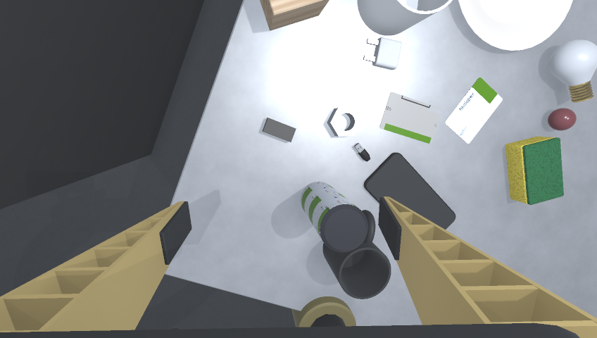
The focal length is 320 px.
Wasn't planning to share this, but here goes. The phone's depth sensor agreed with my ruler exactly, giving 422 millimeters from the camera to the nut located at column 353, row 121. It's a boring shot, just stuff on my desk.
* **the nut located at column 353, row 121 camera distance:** 422 millimeters
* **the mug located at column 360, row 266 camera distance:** 450 millimeters
